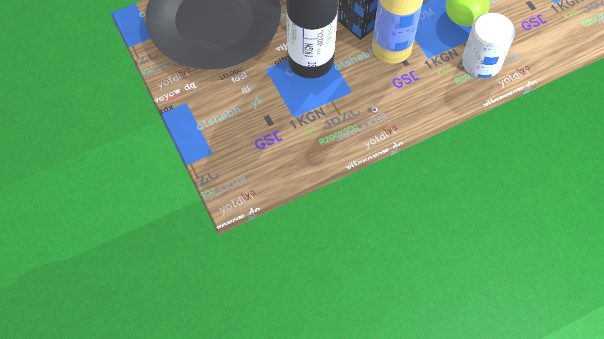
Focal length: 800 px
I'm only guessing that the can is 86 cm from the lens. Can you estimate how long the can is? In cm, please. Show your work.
Distance ≈ 144.5 cm
Edges: (477, 77), (499, 13)
Apparent span = √((499 − 477)² + (77 − 13)²) = 68 px
True span = distance × apparent span / focal length = 144.5 × 68 / 800 = 12.3 cm
